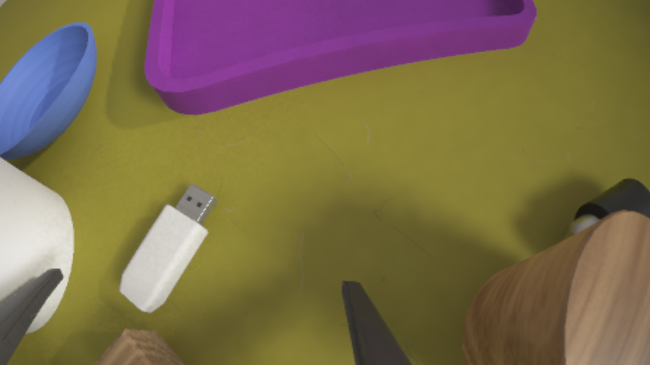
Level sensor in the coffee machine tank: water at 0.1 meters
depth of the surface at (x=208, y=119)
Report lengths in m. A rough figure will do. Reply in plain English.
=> The surface at (x=208, y=119) sits about 0.14 meters away.
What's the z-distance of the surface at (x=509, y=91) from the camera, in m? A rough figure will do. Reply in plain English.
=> It's roughly 0.14 meters from the lens.
